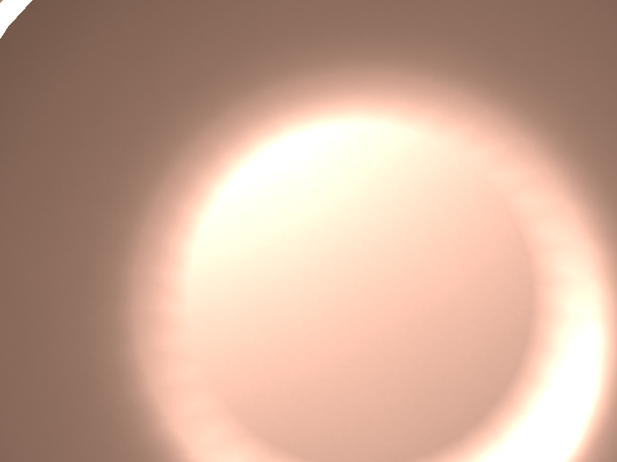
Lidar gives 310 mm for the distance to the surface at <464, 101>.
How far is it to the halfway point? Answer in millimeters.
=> 155 mm
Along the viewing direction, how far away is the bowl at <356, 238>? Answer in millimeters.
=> 309 mm
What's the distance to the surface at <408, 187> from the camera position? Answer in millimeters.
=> 309 mm
